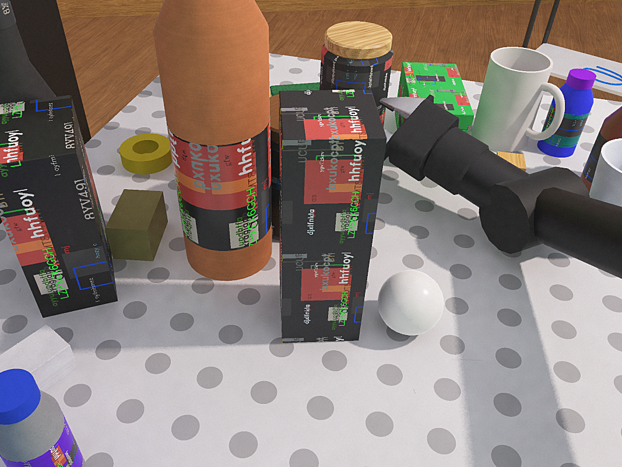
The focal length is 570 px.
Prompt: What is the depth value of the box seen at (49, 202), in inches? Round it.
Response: Its depth is about 17 inches.

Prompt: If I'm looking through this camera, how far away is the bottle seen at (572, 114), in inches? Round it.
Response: Looks like 28 inches.

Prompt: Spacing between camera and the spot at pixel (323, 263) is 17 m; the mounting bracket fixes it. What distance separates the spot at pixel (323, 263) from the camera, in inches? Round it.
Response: That 17 m doesn't fit this picture. I'd estimate 17 inches.

